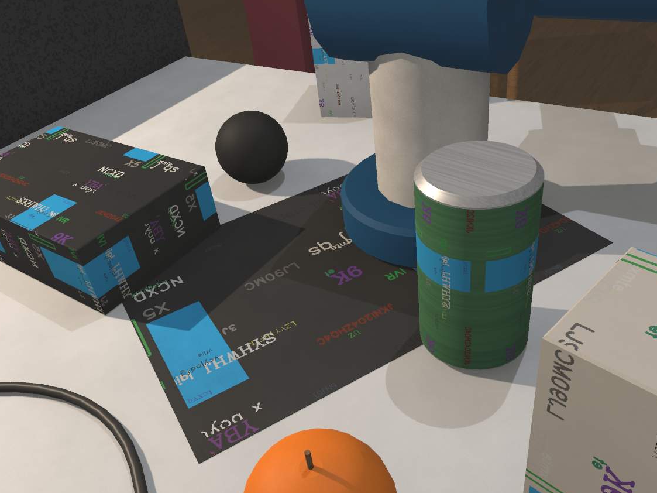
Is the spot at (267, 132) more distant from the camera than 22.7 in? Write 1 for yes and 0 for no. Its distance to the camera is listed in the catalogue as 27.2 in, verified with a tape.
1
